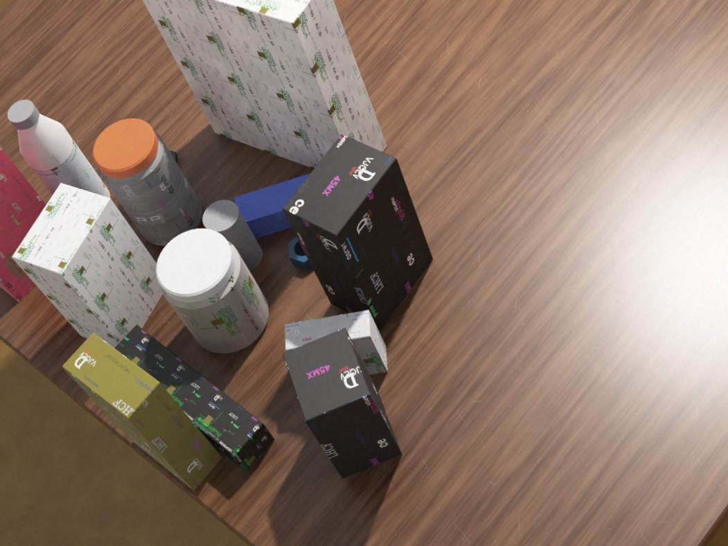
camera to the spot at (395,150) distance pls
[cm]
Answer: Roughly 137.2 centimeters
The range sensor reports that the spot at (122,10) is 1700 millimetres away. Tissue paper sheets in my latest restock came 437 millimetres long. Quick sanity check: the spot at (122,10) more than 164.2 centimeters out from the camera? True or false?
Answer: True
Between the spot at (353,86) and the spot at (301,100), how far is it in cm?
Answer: Roughly 5.9 centimeters
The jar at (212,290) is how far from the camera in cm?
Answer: Roughly 127.1 centimeters
